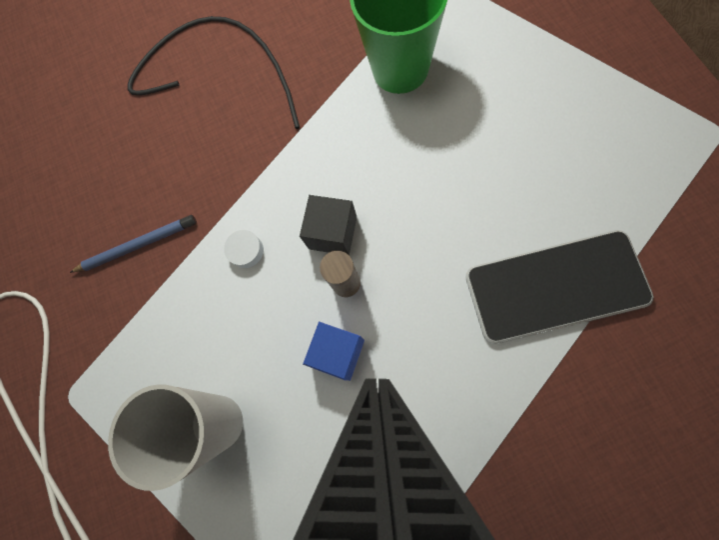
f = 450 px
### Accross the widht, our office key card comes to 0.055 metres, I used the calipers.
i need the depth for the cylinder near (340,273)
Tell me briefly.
About 0.349 metres from the camera.

